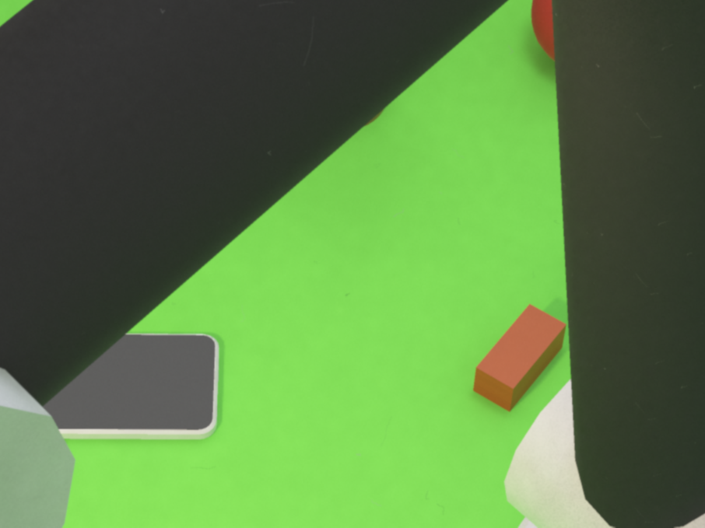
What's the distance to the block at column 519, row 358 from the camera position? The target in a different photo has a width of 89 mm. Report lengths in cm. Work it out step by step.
Actual size ≈ 3.1 cm
Opposite edges: (498, 340), (540, 374)
Apparent size = √((540 - 498)² + (374 - 340)²) = 54 px
Focal length ≈ 2080 px
Depth = focal length × actual size / apparent size = 2080 × 3.1 / 54 = 119.4 cm
